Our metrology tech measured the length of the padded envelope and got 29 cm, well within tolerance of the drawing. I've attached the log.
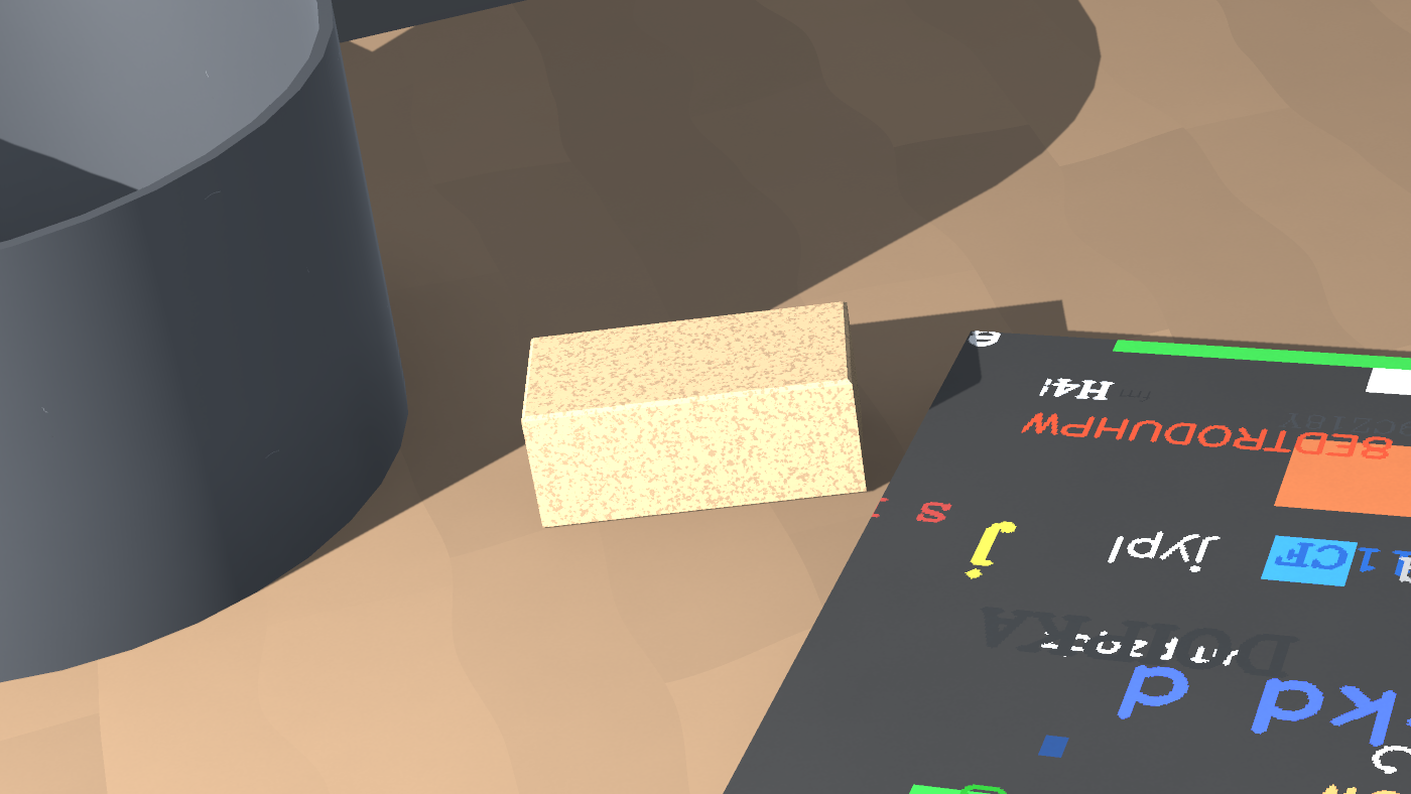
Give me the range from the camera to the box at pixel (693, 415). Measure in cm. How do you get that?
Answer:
True span: about 6.9 cm
Endpoints: (524, 435), (859, 396)
Span in the image = sqrt((859 - 524)^2 + (435 - 396)^2) = 337 px
Focal length: about 2980 px
Distance = focal length * true span / span in the image = 2980 * 6.9 / 337 = 61.0 cm
